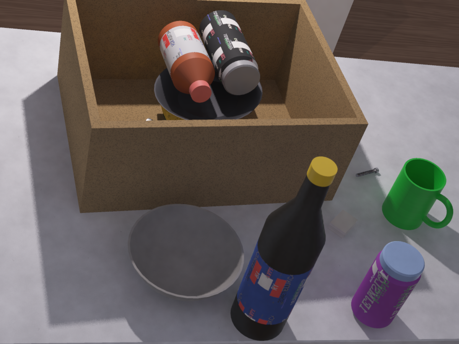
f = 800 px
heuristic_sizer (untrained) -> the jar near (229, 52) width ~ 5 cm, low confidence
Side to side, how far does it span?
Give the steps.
Depth ≈ 120.5 cm
Opposite edges: (211, 61), (247, 44)
Span in pixels = √((247 − 211)² + (61 − 44)²) = 40 px
Physical span = depth × span in pixels / focal length = 120.5 × 40 / 800 = 6.0 cm
